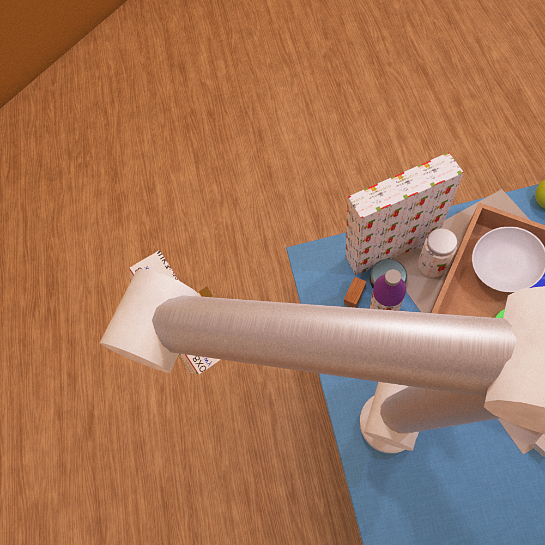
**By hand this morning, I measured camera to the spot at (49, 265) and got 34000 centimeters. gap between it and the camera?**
Roughly 212 centimeters. The 34000 centimeters figure must have the wrong number or unit.

